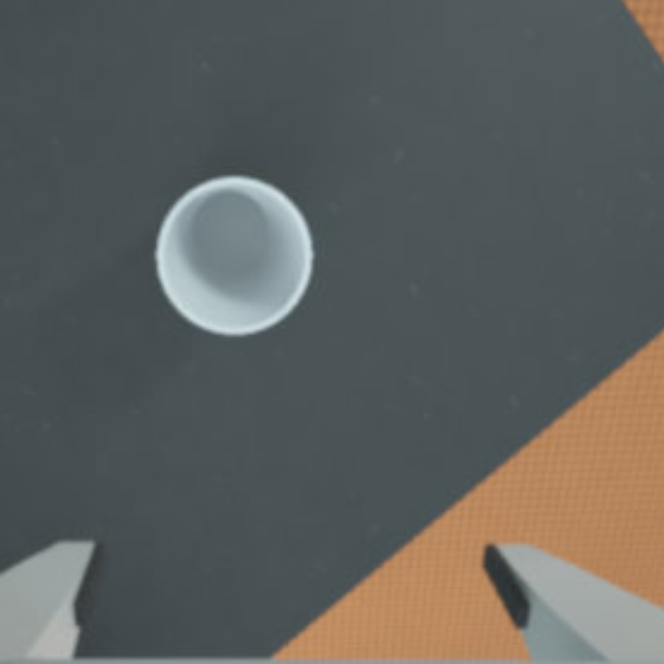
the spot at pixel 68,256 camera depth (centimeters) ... 50.3
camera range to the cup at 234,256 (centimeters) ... 51.8
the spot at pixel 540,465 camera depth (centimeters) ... 136.6
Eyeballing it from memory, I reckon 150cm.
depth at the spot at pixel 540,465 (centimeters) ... 136.6
